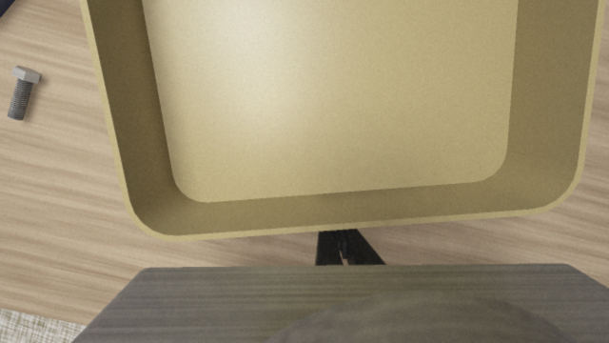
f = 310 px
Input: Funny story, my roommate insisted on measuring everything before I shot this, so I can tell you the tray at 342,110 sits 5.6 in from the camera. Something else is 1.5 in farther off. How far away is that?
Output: 7.1 in
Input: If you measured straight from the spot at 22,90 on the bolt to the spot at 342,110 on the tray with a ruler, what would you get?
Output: 5.6 in
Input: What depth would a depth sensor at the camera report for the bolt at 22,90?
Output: 5.3 in
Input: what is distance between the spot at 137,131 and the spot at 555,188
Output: 6.4 in
